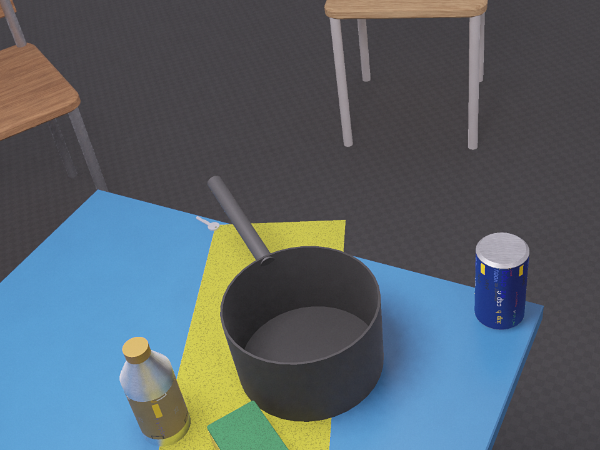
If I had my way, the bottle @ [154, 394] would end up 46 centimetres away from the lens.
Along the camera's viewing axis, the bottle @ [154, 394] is 93.1 centimetres out.
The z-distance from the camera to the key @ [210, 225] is 130 centimetres.
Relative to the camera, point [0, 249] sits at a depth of 232.1 centimetres.
